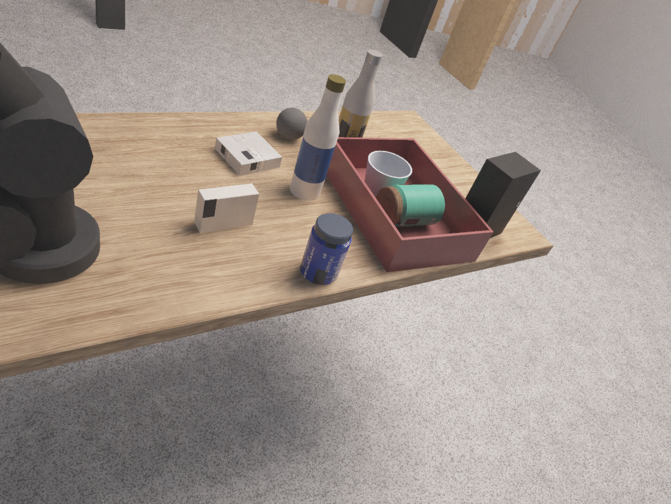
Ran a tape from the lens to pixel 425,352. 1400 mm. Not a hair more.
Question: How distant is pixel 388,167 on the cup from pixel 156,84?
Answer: around 1507 mm

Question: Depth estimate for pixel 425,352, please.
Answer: 1400 mm

